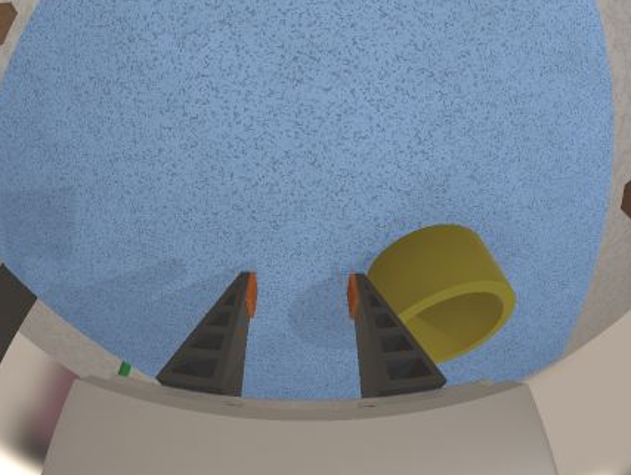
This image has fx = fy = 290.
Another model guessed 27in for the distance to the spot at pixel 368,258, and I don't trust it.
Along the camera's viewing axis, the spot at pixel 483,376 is 14in out.
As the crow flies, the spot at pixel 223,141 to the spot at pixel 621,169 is 82in.
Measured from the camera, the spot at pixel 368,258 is 7in away.
